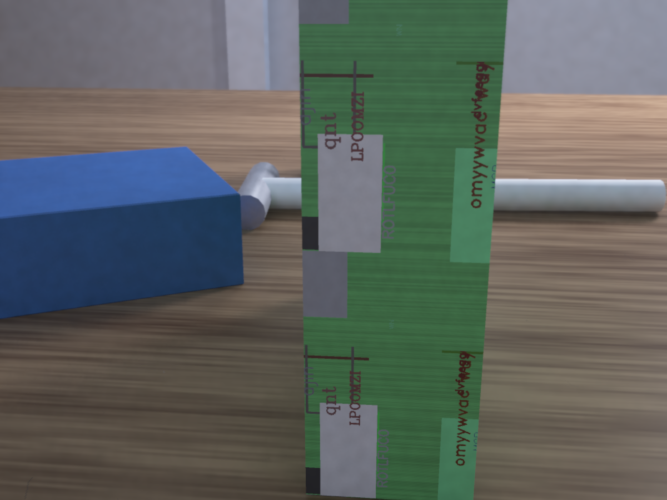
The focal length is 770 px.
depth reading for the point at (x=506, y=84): 2960 millimetres
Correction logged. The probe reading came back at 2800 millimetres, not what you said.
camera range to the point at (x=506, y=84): 2800 millimetres
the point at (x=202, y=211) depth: 415 millimetres
